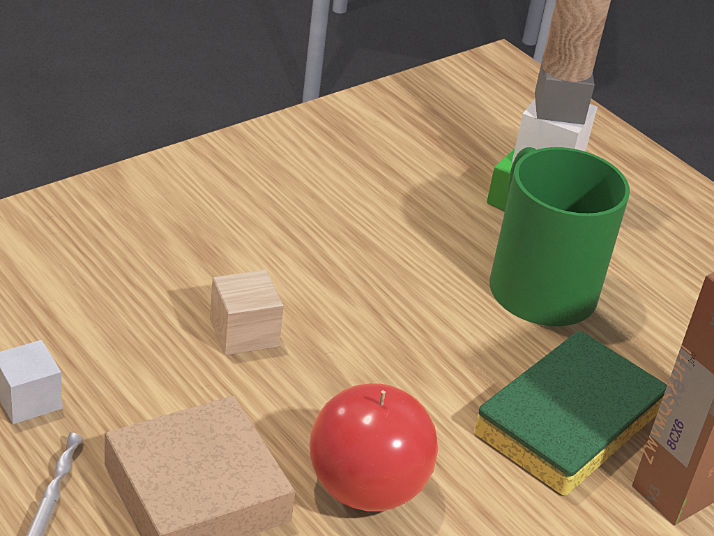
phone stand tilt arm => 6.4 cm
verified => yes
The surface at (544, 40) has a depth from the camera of 230.8 cm.
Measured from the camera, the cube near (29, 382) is 84.1 cm away.
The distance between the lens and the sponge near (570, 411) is 88.5 cm.
